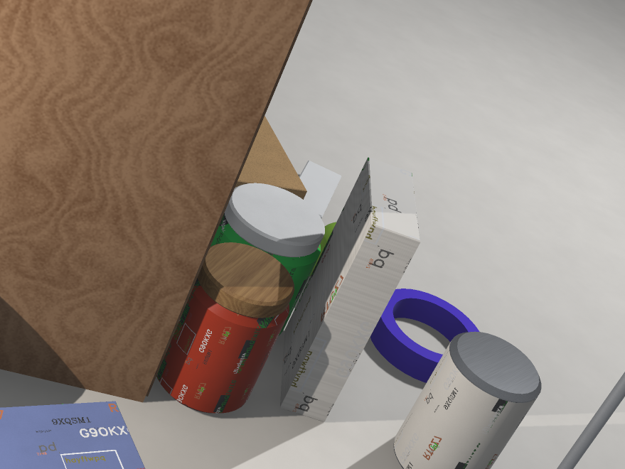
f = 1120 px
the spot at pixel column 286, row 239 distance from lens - 863 mm
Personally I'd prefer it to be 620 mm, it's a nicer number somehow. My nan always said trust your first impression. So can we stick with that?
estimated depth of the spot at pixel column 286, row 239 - 863 mm
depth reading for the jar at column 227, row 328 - 779 mm
